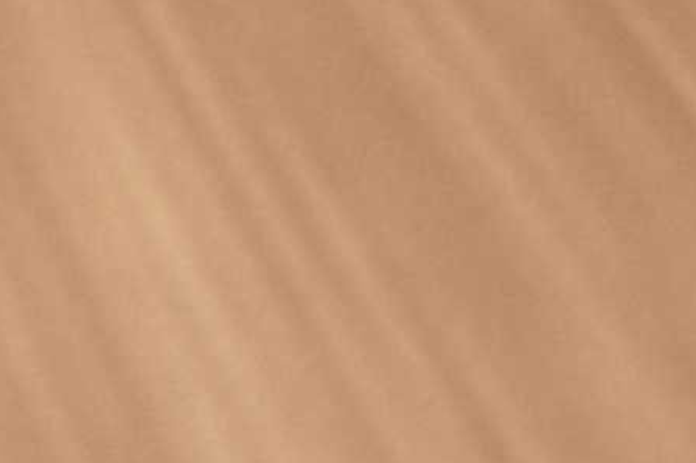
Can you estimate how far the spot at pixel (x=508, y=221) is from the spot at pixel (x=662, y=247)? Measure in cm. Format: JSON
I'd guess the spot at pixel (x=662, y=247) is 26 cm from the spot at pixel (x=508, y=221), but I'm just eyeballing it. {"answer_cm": 1.1}
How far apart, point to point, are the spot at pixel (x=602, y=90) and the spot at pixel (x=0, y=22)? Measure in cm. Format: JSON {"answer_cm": 4.6}
